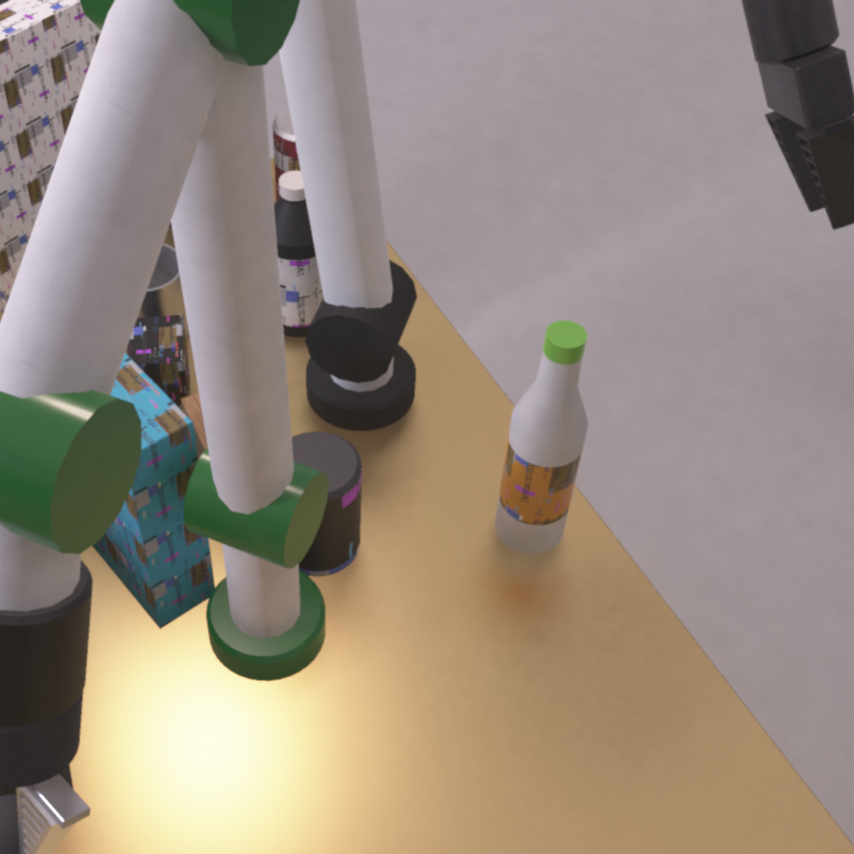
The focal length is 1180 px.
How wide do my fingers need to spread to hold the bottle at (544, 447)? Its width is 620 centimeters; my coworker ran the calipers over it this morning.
It looks closer to 5.8 centimeters, so I'd double-check that 620 centimeters.
